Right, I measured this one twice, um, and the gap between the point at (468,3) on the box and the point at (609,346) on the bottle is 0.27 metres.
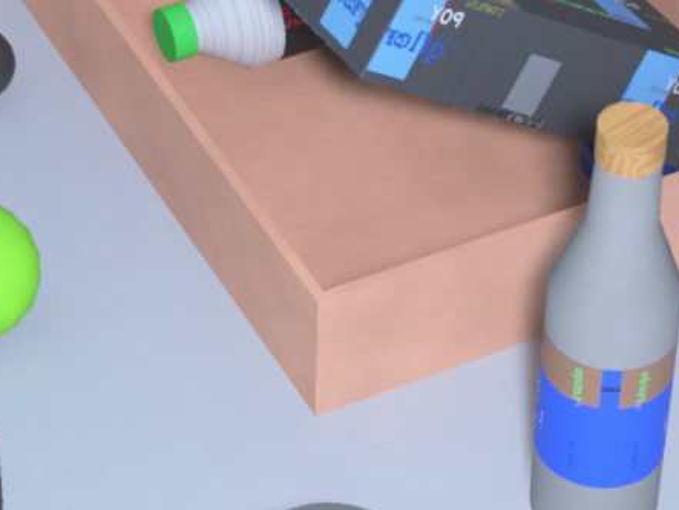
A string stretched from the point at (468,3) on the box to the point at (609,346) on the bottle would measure 0.27 metres.
